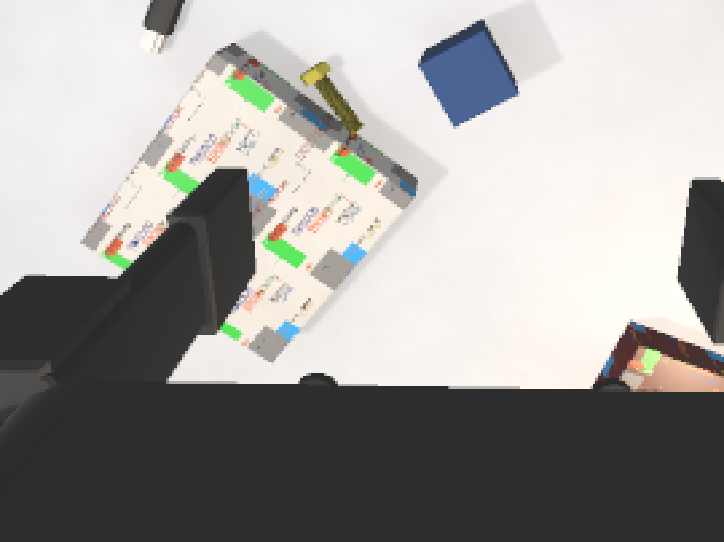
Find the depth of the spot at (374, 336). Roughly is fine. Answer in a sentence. The depth at the spot at (374, 336) is 21 inches.
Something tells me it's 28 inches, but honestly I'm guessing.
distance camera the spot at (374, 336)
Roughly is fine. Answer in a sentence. The camera is separated from the spot at (374, 336) by 21 inches.
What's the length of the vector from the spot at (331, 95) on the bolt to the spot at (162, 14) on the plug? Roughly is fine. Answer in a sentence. Going straight from the spot at (331, 95) on the bolt to the spot at (162, 14) on the plug covers 5 inches.
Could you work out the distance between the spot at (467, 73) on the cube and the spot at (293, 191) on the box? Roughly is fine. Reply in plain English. Straight-line distance, the spot at (467, 73) on the cube to the spot at (293, 191) on the box: 6 inches.
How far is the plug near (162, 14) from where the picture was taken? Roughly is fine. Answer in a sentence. The z-distance from the camera to the plug near (162, 14) is 16 inches.
